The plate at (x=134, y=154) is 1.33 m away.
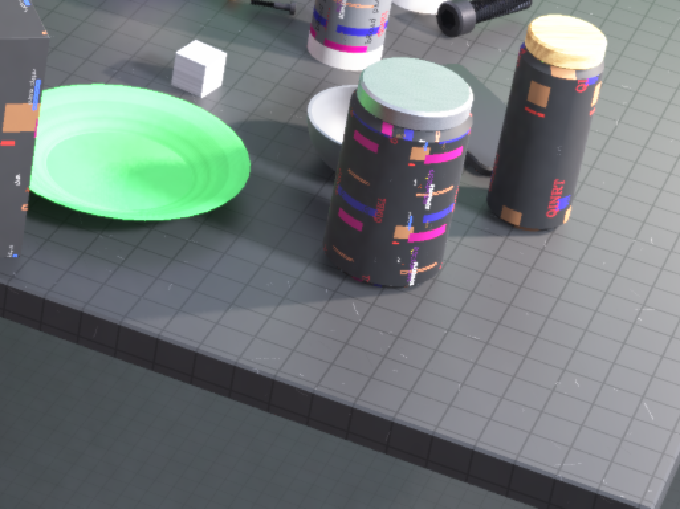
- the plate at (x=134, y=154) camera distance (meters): 1.33
